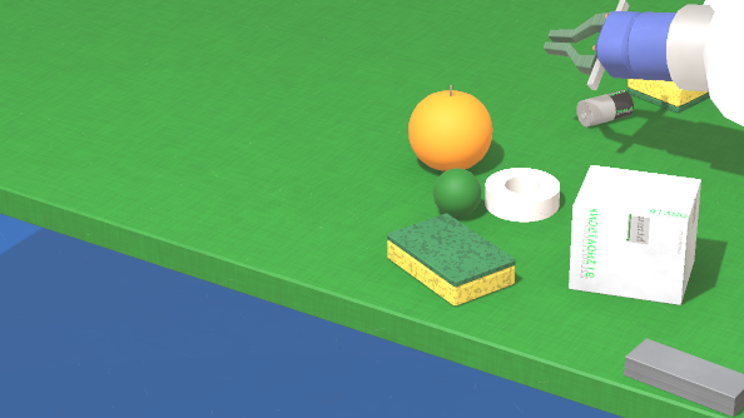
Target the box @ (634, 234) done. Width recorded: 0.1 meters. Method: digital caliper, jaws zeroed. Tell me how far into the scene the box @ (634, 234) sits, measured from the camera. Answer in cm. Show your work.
Real size ~ 10.0 cm (given)
Opposite edges: (572, 226), (695, 242)
Size in the image = sqrt((695 - 572)**2 + (242 - 226)**2) = 124 px
Focal length ~ 1920 px
Distance from the camera = focal length * real size / size in the image = 1920 * 10.0 / 124 = 154.8 cm
